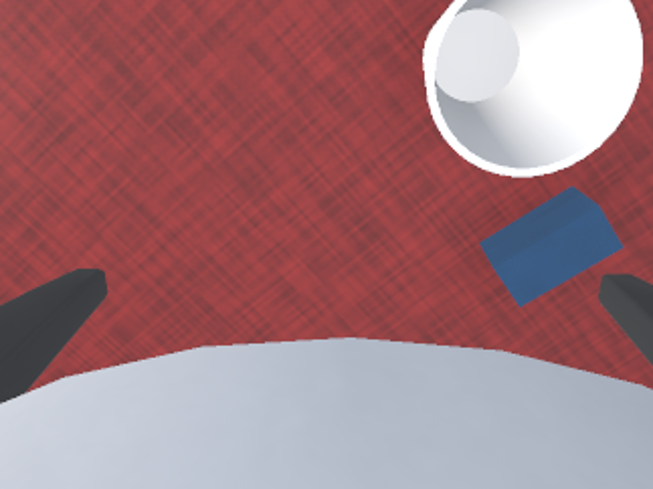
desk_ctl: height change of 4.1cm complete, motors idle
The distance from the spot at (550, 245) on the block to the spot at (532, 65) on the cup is 8.6cm.
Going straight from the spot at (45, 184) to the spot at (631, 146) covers 31.4cm.
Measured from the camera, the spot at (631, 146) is 28.3cm away.
